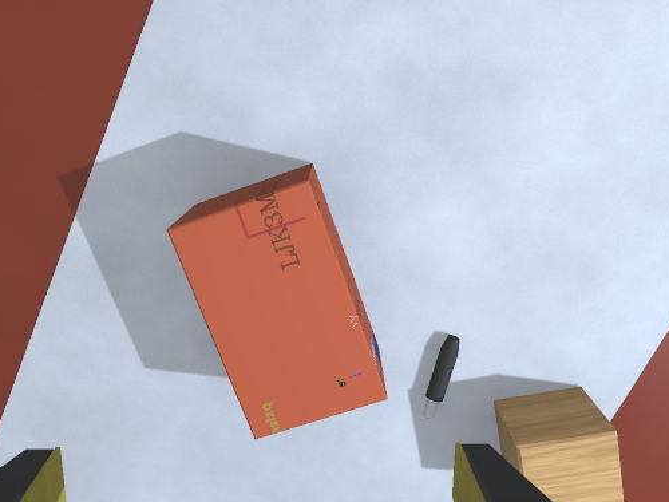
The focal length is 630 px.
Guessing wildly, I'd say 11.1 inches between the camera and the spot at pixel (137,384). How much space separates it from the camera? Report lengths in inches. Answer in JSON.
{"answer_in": 12.3}

